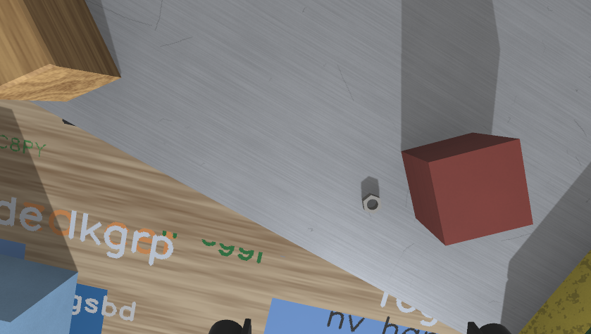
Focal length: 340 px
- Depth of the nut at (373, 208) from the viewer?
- Approx. 7.5 in.
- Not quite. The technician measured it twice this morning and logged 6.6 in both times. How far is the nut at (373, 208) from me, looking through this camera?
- 6.6 in.
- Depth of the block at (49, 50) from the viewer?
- Approx. 4.6 in.
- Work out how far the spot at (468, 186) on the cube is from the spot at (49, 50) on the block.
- Approx. 6.3 in.
